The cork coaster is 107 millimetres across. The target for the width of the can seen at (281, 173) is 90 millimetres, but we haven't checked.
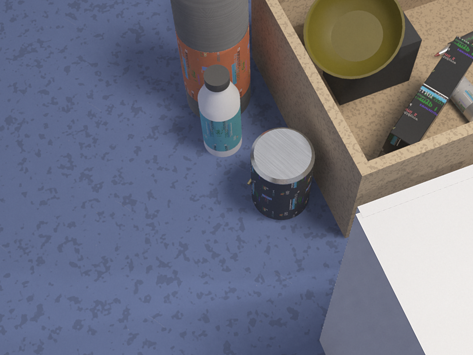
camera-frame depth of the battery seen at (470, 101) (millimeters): 920
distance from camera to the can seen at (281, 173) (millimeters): 787
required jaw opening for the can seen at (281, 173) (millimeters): 70
